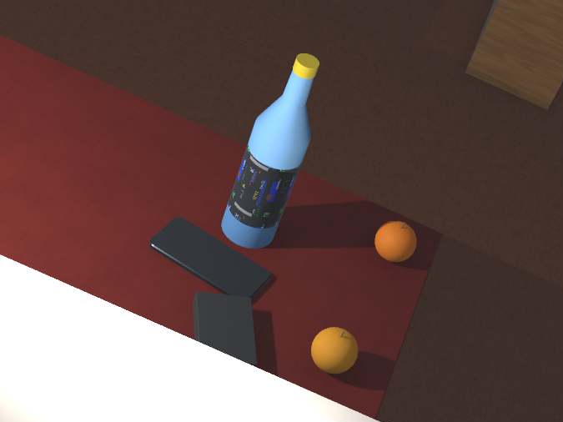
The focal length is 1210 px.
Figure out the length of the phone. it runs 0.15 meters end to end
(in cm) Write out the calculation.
Actual size = 15.0 cm (from the question)
No estimate is needed, so the answer is 15.0 cm.
